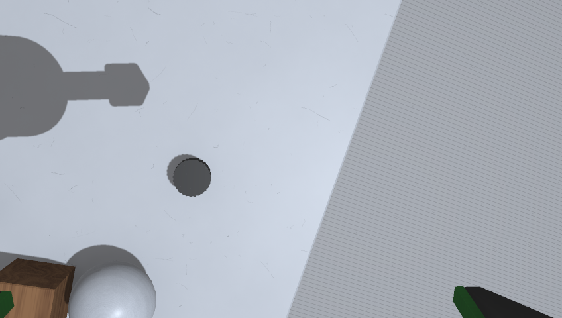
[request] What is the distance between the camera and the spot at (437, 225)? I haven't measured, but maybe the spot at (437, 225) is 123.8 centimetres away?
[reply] 146.7 centimetres
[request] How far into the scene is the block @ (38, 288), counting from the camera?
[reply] 35 centimetres
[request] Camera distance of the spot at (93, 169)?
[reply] 39.8 centimetres
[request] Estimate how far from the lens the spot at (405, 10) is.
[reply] 138.4 centimetres
